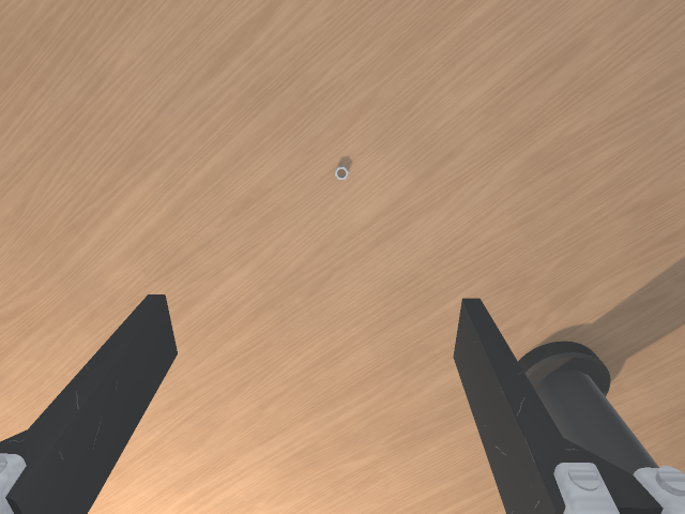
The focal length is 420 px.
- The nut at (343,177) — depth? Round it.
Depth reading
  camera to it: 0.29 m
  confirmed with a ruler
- 0.29 m.
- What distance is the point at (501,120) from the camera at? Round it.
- 0.28 m.
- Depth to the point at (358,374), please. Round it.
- 0.37 m.
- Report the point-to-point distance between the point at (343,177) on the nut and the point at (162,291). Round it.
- 0.17 m.
